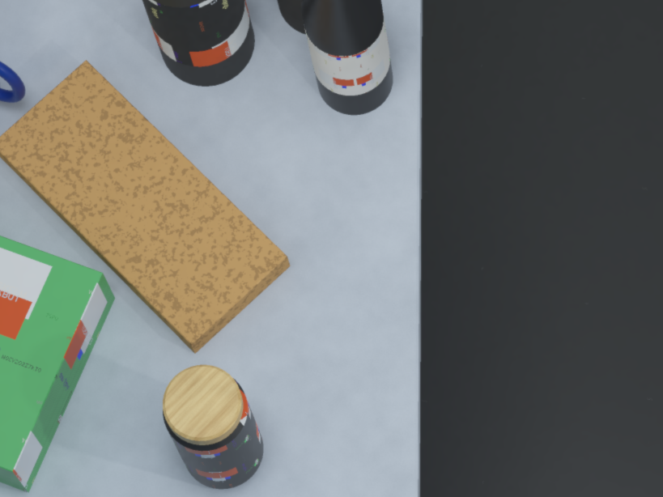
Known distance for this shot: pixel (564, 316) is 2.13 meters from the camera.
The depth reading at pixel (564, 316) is 2.13 meters.
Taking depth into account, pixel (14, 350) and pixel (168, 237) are 0.12 meters apart.
